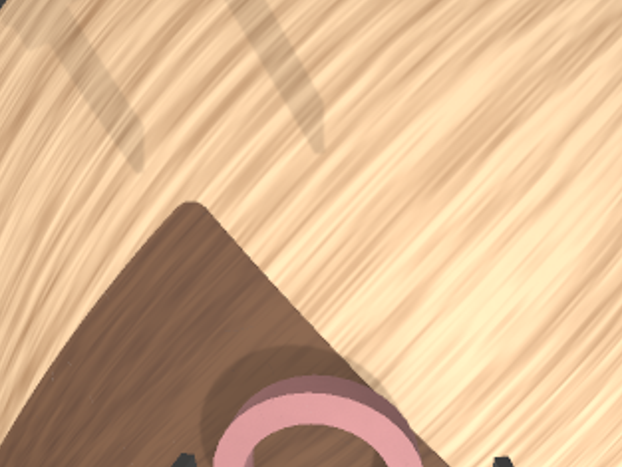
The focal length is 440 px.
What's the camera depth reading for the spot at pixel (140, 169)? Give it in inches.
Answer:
8.7 inches
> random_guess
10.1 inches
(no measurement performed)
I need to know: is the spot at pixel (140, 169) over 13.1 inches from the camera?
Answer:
no
